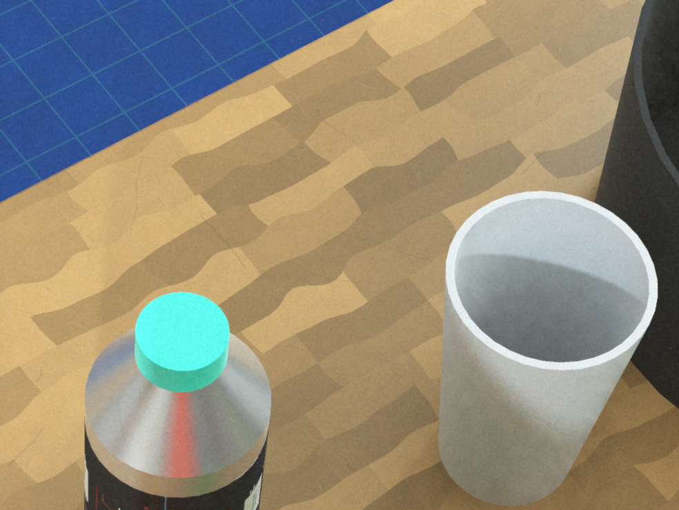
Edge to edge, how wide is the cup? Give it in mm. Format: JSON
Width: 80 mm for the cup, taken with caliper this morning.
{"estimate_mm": 80}
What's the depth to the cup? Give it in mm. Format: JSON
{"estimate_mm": 1059}
